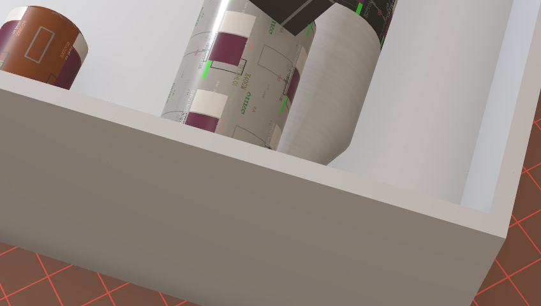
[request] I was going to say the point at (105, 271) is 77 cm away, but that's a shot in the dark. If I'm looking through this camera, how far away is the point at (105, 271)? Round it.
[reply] 70 cm
